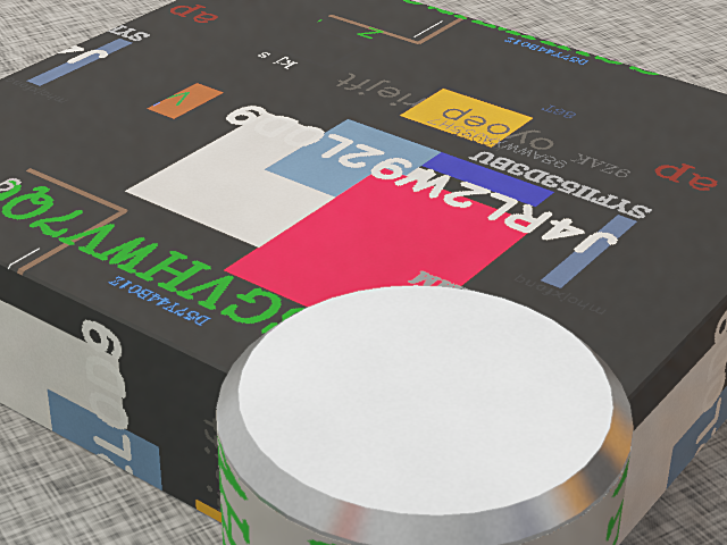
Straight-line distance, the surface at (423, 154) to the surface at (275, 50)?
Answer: 8.9 cm
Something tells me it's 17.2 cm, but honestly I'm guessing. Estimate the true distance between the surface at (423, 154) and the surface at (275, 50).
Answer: 8.9 cm
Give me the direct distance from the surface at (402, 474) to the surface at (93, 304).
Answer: 16.3 cm
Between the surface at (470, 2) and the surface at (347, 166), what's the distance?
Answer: 26.6 cm
